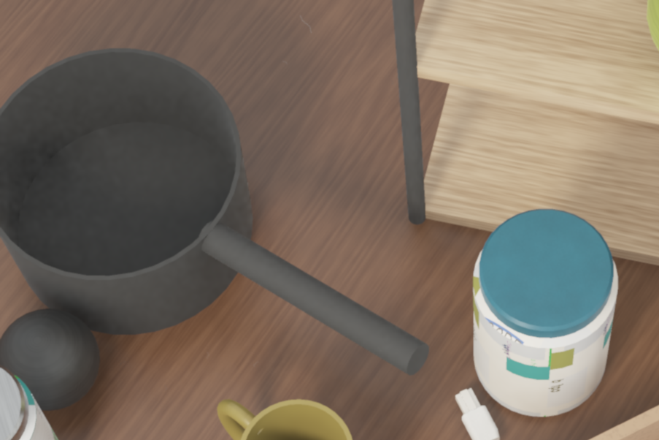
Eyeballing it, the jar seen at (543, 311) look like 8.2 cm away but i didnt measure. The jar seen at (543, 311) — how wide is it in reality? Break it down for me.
Depth ≈ 119.1 cm
Edge pixels: (473, 312), (613, 312)
Apparent size = 613 - 473 = 140 px
Focal length ≈ 1950 px
Physical size = depth · apparent size / focal length = 119.1 · 140 / 1950 = 8.6 cm
